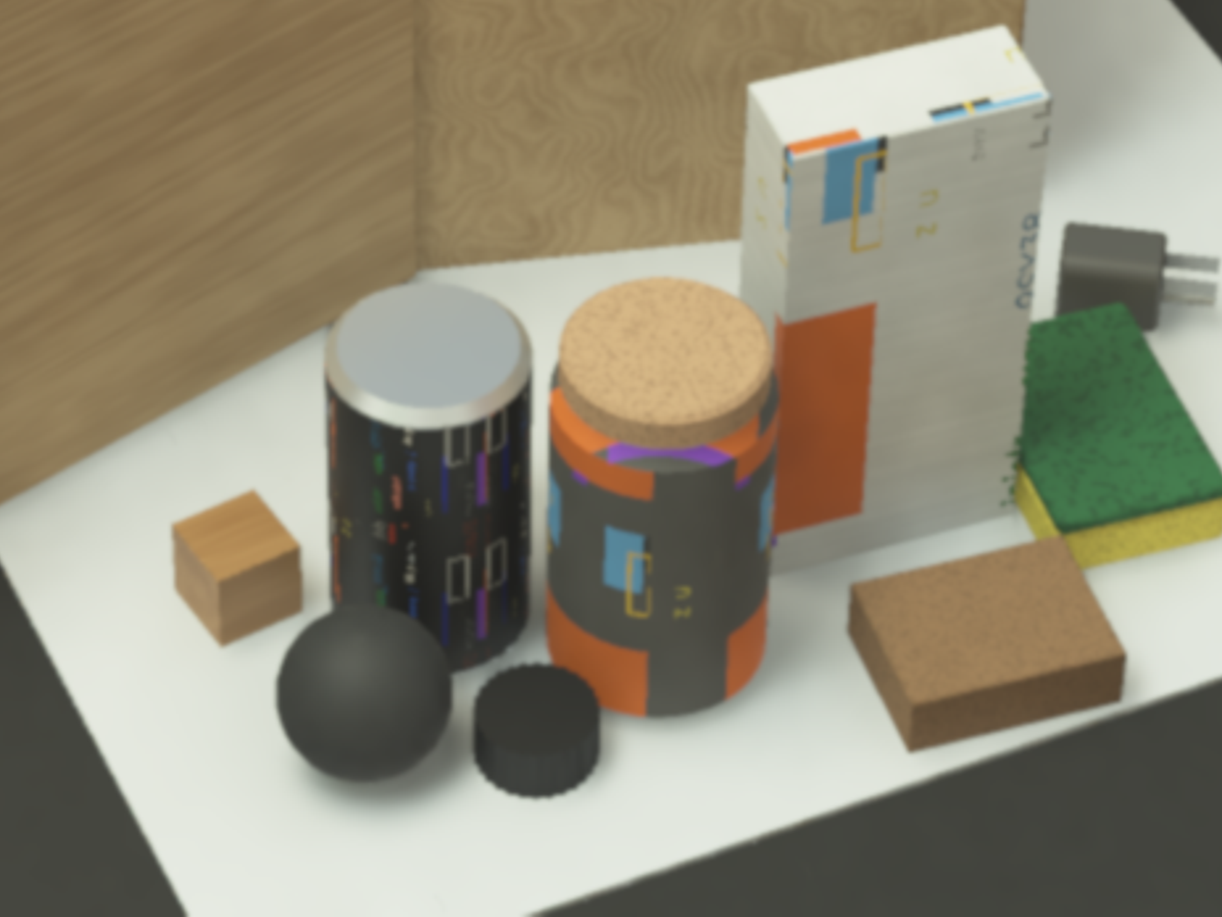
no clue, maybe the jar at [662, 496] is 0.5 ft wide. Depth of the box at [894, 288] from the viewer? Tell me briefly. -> I'd estimate 5.7 ft.
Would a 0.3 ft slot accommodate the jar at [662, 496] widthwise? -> Yes.
